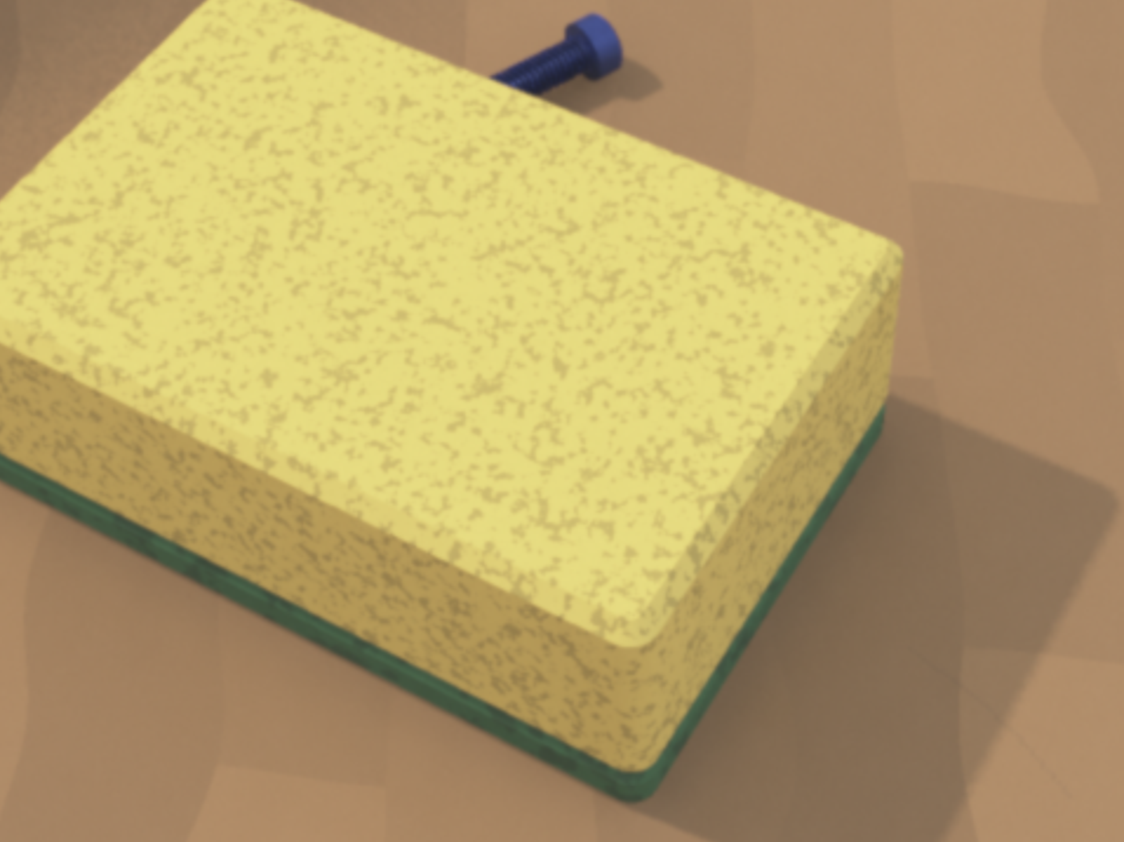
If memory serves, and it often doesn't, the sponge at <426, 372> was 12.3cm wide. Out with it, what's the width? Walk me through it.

Depth ≈ 28.4 cm
Endpoints: (265, 617), (533, 99)
Size in pixels = √((533 - 265)² + (617 - 99)²) = 583 px
Focal length ≈ 2340 px
Actual size = depth · size in pixels / focal length = 28.4 · 583 / 2340 = 7.1 cm
